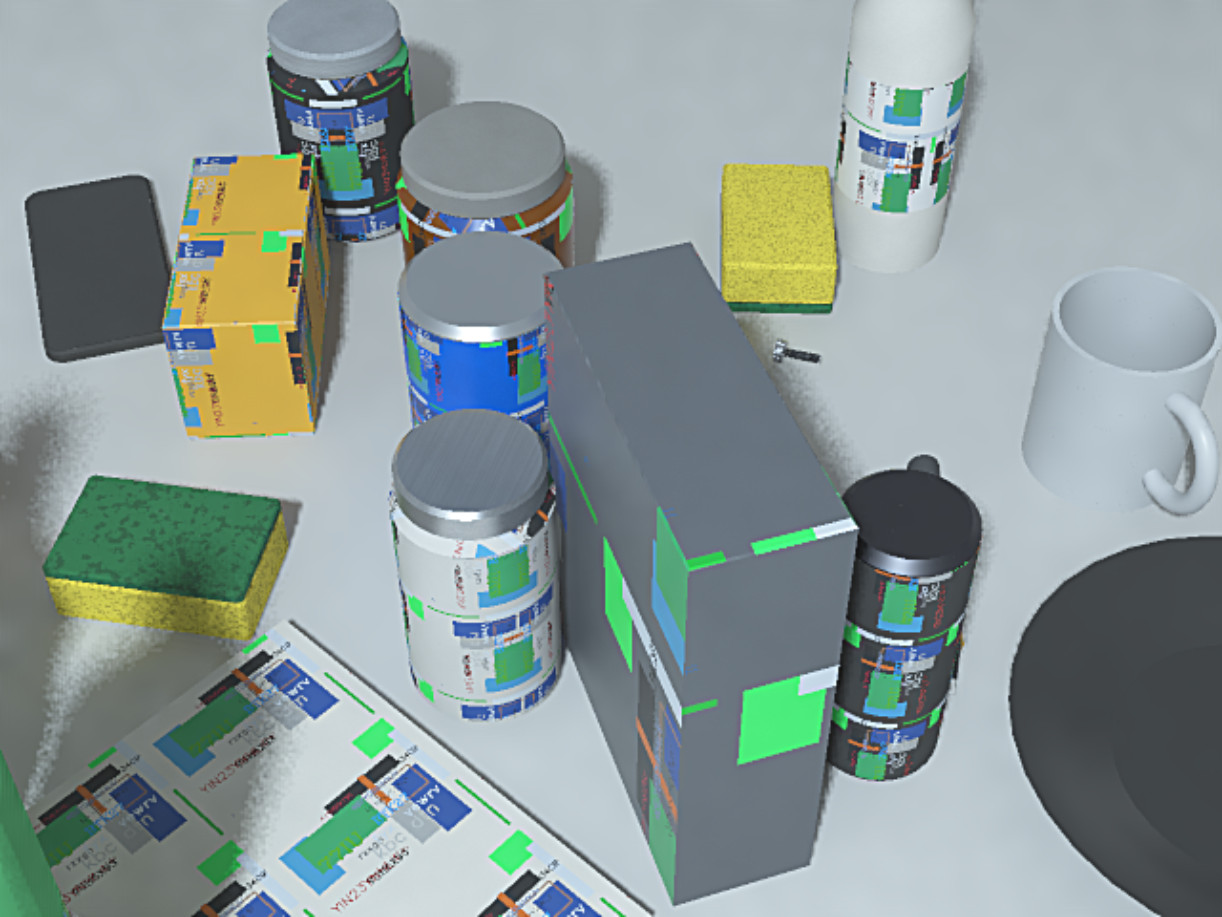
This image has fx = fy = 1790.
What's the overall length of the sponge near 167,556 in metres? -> 0.095 m
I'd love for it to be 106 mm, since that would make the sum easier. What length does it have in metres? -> 0.095 m
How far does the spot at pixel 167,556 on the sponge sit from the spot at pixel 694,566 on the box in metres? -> 0.31 m
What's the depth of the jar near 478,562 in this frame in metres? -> 0.671 m
